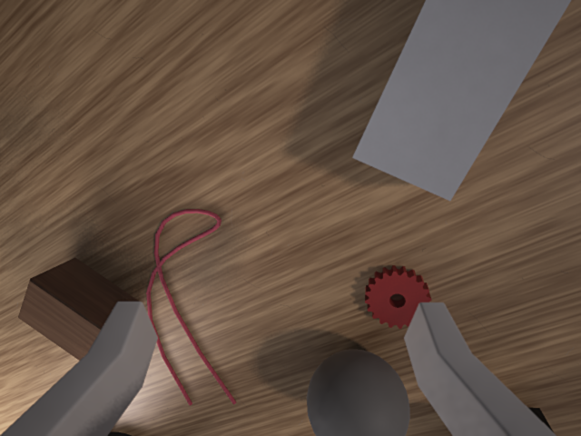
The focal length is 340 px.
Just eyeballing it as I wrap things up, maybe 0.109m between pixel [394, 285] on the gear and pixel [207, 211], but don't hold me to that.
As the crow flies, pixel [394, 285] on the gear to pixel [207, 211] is 0.14m.
